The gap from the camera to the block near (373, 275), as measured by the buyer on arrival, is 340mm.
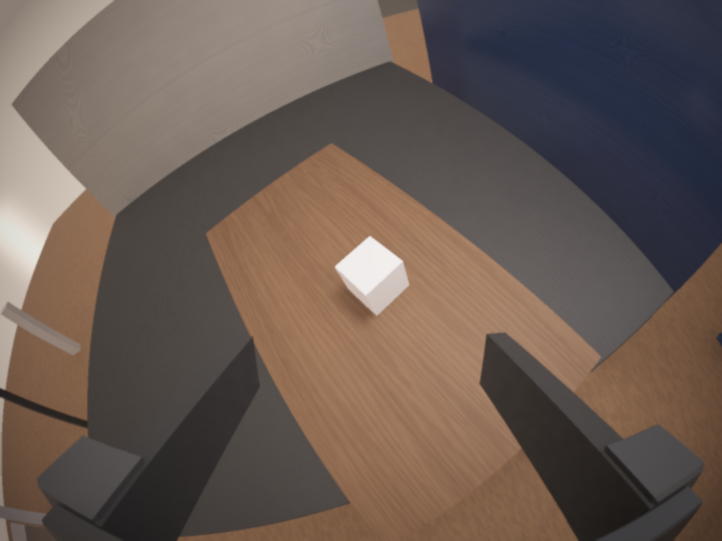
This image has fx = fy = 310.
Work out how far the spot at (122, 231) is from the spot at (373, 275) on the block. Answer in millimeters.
776mm
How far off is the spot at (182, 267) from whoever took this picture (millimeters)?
529mm
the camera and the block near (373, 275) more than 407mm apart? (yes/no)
No
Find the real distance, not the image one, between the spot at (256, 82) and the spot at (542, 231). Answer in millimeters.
760mm
